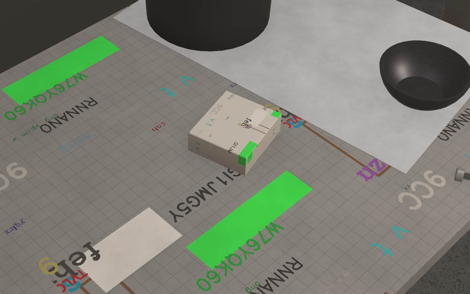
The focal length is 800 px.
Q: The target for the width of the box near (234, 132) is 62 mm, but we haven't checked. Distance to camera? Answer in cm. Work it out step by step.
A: True span ~ 8.0 cm
Edge pixels: (202, 117), (267, 146)
Span in the image = sqrt((267 - 202)**2 + (146 - 117)**2) = 71 px
Distance from the camera = focal length * true span / span in the image = 800 * 8.0 / 71 = 90.1 cm
